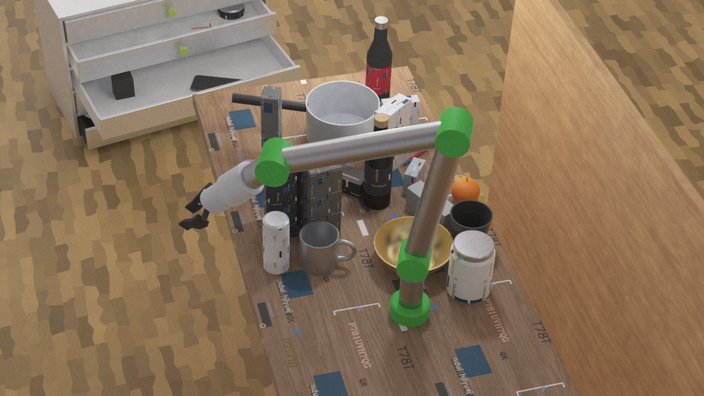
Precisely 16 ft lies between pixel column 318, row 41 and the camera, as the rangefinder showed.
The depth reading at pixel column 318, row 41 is 16 ft.
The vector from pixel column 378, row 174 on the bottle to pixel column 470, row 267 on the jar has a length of 1.2 ft.
